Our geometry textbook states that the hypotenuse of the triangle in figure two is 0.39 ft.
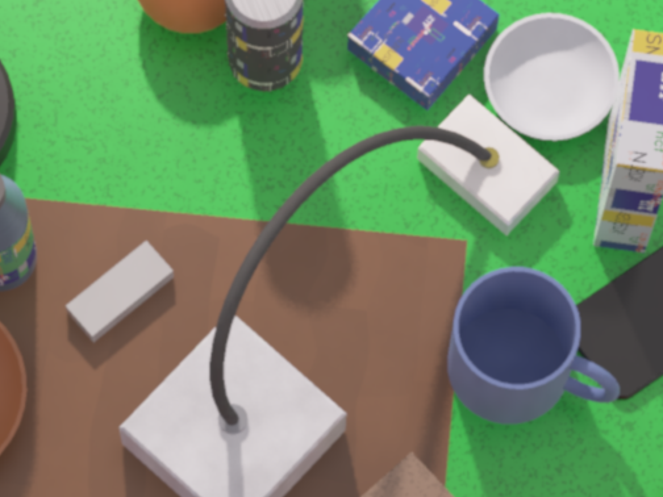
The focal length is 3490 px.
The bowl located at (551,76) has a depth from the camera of 8 ft.
